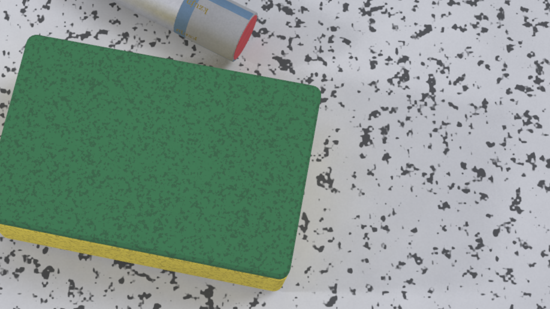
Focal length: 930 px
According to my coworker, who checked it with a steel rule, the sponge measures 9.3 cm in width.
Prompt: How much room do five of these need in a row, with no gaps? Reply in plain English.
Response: That would be 46.5 cm.

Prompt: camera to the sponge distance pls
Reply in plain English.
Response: The depth is 40.3 cm.

